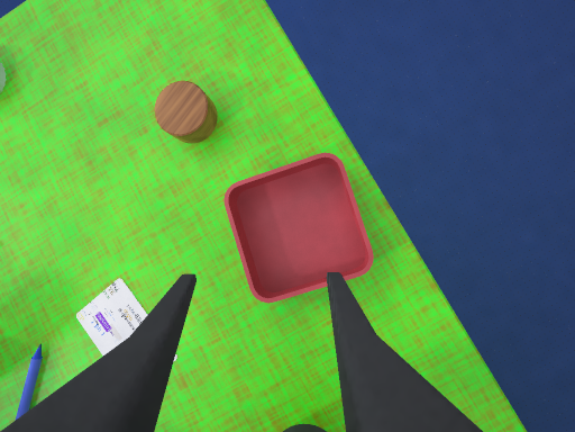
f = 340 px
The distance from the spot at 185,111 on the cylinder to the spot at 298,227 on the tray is 0.128 m.
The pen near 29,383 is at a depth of 0.293 m.
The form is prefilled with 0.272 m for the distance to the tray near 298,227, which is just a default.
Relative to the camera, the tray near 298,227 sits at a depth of 0.275 m.
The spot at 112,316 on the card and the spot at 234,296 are 0.109 m apart.
